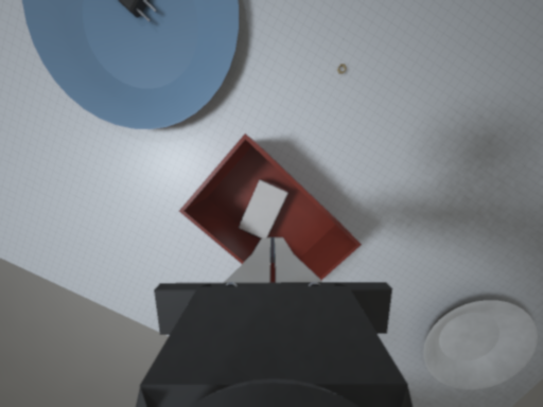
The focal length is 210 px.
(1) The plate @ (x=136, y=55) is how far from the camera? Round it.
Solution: 25 centimeters
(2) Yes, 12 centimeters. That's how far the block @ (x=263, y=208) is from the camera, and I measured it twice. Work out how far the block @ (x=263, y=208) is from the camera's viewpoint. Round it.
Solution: 12 centimeters
